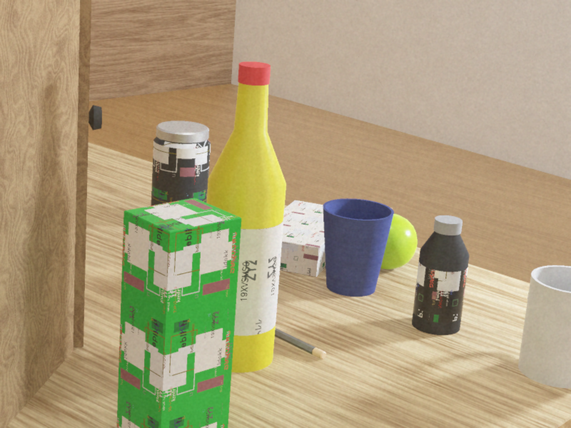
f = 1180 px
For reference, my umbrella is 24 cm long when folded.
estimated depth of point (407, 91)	475 cm
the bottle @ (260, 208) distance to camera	112 cm
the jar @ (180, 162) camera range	154 cm
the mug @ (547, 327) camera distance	118 cm
